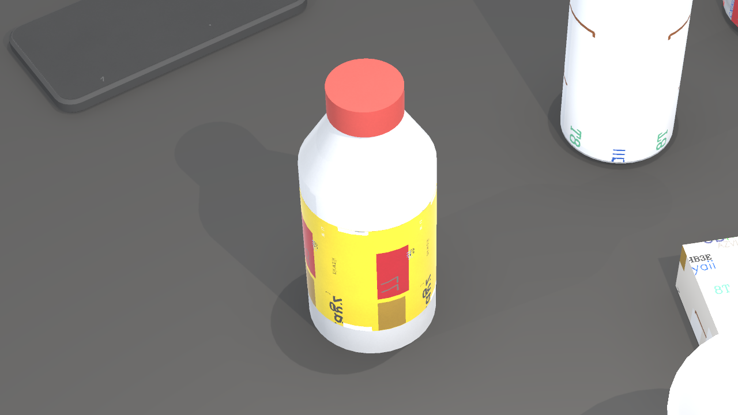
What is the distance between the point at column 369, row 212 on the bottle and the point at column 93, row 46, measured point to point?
9.8 in

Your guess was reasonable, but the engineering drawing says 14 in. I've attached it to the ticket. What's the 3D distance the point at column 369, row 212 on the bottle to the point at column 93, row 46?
14 in

